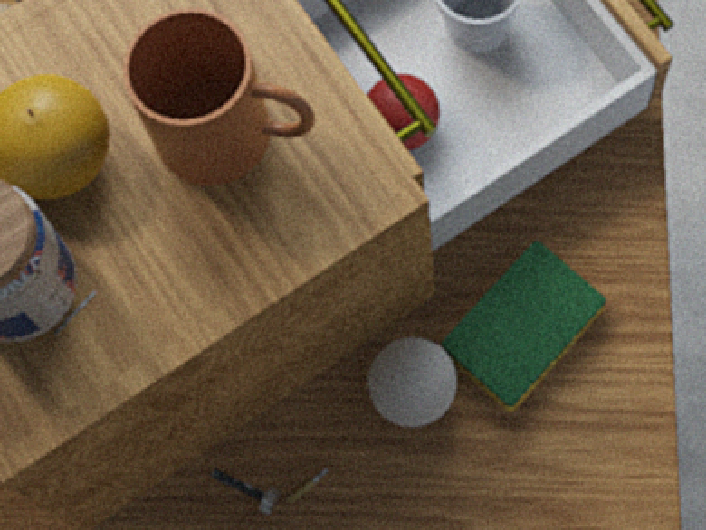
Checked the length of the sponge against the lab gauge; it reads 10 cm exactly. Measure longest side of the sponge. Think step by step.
Actual size ≈ 10.0 cm, as given
No estimate is needed, so the answer is 10.0 cm.
